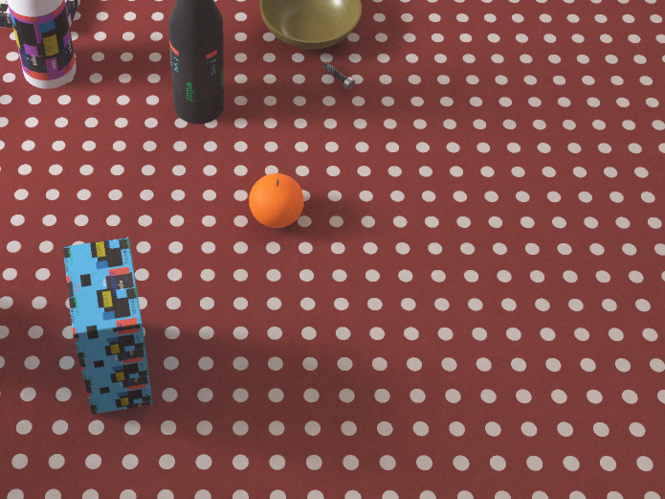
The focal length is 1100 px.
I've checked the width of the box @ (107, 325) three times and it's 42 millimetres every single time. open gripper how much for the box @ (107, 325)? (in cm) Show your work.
Real size = 4.2 cm (from the question)
No estimate is needed, so the answer is 4.2 cm.
